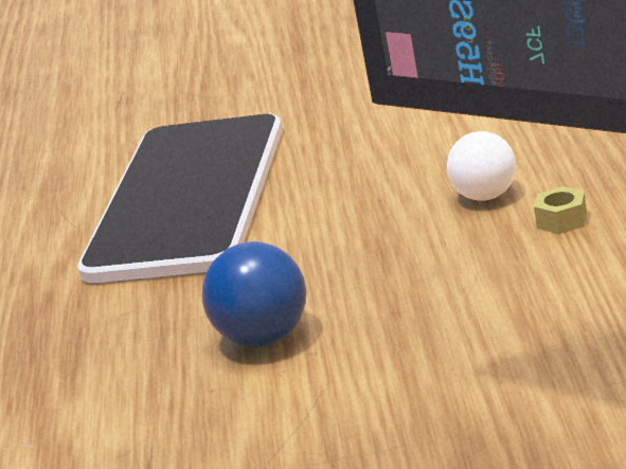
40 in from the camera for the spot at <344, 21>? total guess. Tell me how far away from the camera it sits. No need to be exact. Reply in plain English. The spot at <344, 21> has a depth from the camera of 37 in.
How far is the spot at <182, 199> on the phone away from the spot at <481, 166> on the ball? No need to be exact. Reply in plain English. The distance from the spot at <182, 199> on the phone to the spot at <481, 166> on the ball is 6 in.
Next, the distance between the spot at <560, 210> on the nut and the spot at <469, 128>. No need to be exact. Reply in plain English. Measured point to point, the spot at <560, 210> on the nut and the spot at <469, 128> are 5 in apart.
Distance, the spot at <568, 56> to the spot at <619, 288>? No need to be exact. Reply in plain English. The 3D distance between the spot at <568, 56> and the spot at <619, 288> comes to 6 in.
